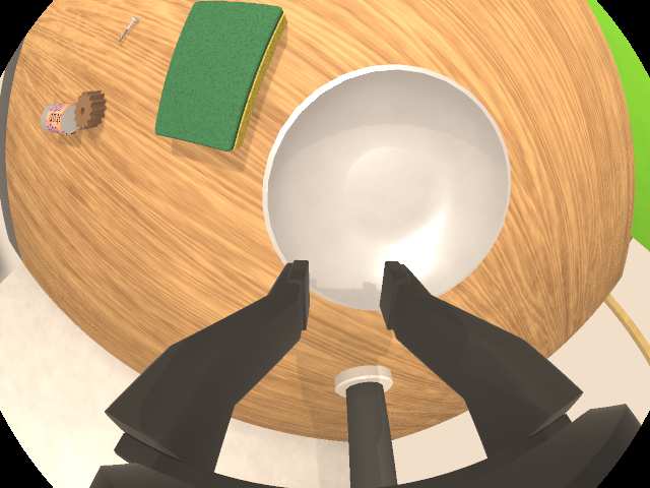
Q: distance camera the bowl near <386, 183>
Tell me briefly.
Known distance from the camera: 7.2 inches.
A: Along the camera's viewing axis, the bowl near <386, 183> is 7.2 inches out.
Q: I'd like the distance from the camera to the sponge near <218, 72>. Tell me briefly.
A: The z-distance from the camera to the sponge near <218, 72> is 4.5 inches.
